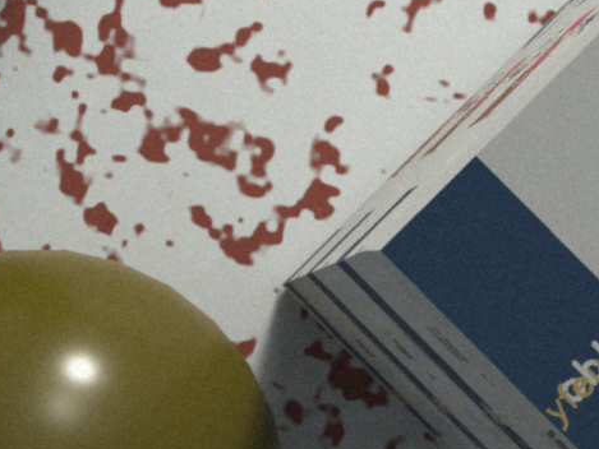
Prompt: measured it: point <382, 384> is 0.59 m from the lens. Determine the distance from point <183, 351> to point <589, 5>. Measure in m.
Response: 0.102

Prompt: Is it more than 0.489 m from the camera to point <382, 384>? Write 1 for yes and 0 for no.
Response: 1

